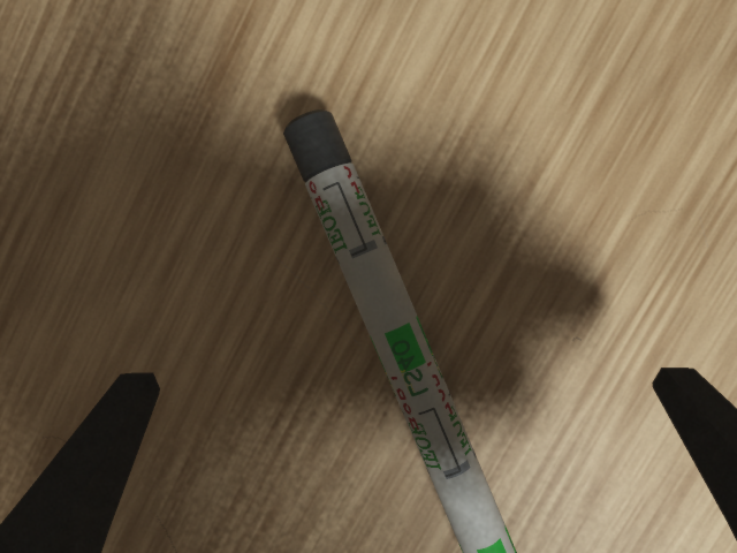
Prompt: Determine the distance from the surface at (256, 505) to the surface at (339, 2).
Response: 13.4 centimeters

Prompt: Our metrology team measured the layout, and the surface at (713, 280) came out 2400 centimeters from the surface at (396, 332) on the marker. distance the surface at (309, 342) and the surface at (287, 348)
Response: 0.6 centimeters

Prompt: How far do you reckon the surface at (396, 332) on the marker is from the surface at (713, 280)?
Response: Roughly 8.2 centimeters. The 2400 centimeters figure must have the wrong number or unit.

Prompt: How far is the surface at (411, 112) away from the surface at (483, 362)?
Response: 6.7 centimeters

